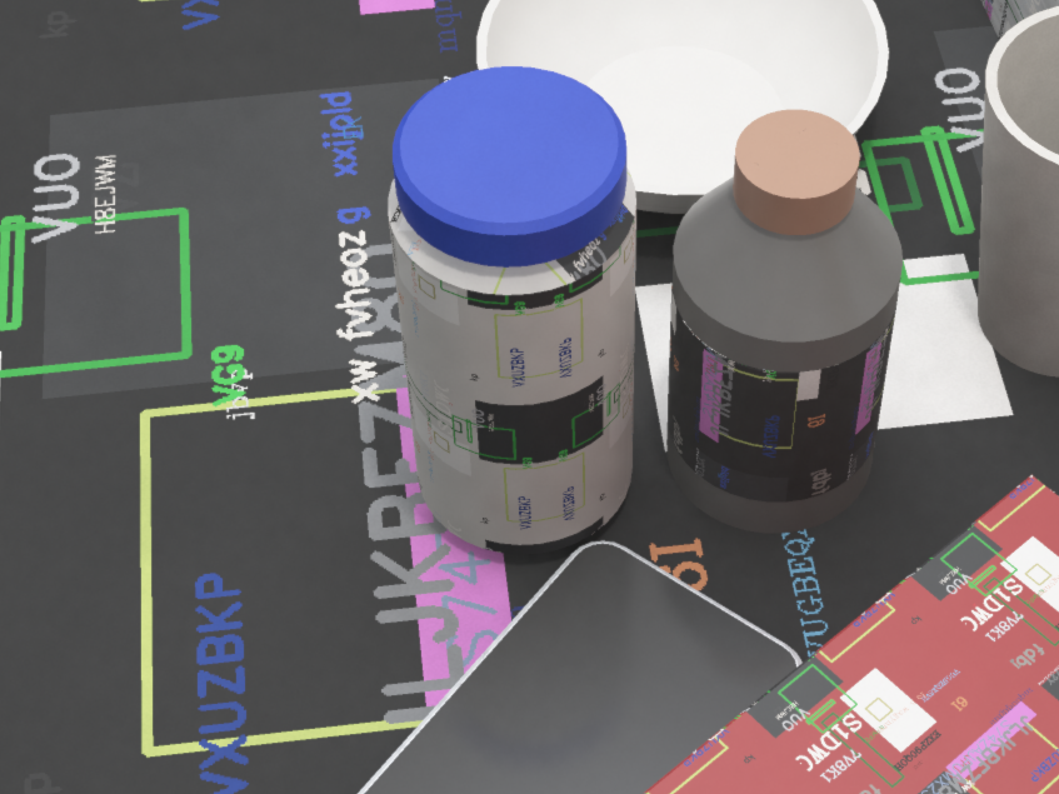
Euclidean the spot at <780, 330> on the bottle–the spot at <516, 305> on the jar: 7 cm
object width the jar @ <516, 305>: 5.8 cm
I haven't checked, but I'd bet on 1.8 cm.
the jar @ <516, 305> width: 5.8 cm
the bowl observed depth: 73.6 cm
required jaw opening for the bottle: 5.6 cm
